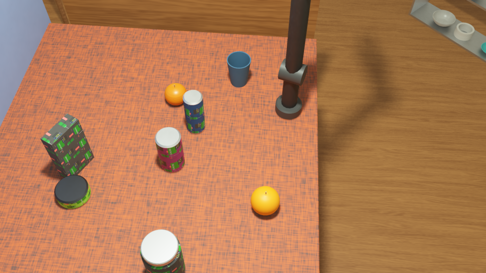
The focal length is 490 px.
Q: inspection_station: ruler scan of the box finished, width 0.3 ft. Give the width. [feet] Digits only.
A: 0.3
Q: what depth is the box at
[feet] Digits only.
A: 3.7
